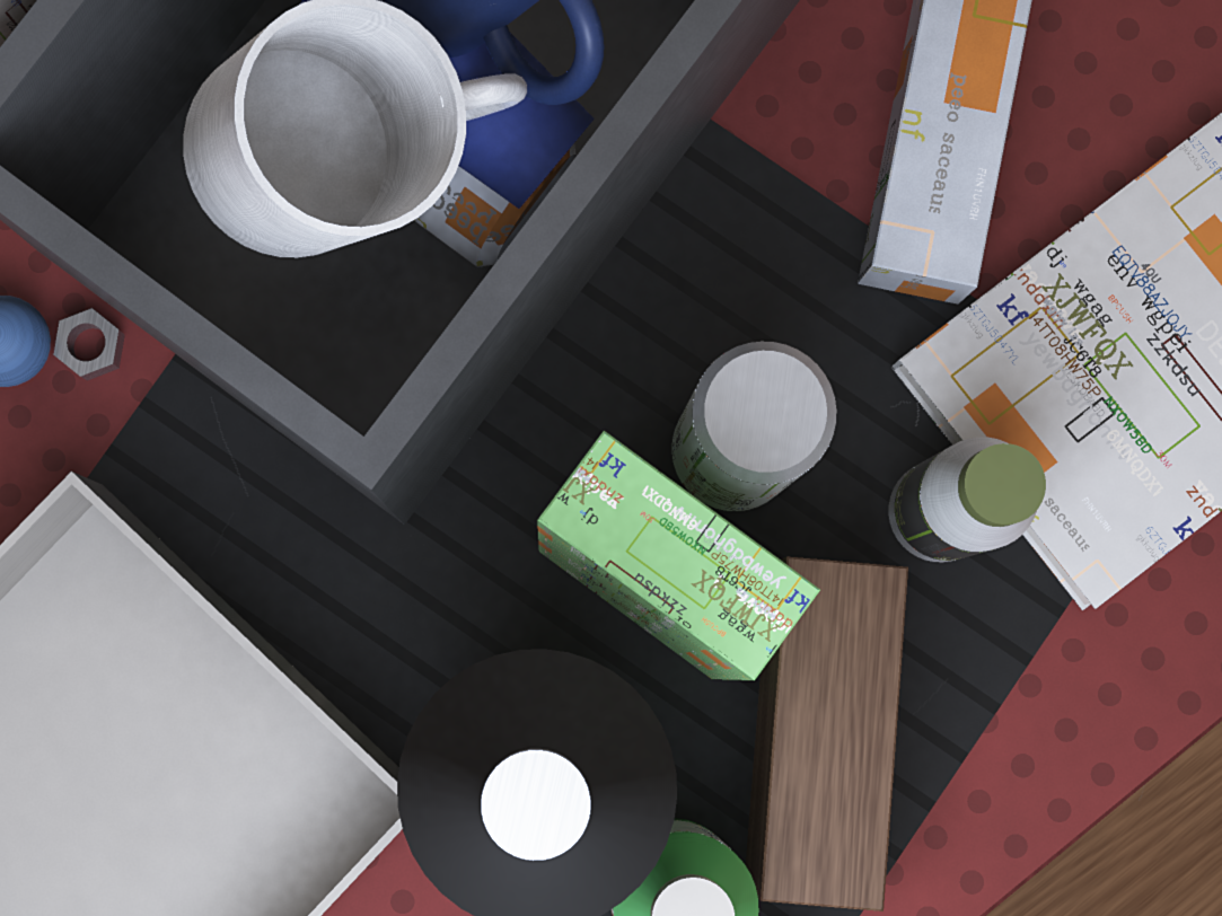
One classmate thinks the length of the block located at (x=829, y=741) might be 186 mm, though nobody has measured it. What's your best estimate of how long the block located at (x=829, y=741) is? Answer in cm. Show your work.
Distance from the camera ≈ 81.6 cm
Edges: (813, 904), (839, 561)
Apparent span = √((839 - 813)² + (904 - 561)²) = 344 px
Focal length ≈ 2080 px
Actual span = distance from the camera × apparent span / focal length = 81.6 × 344 / 2080 = 13.5 cm
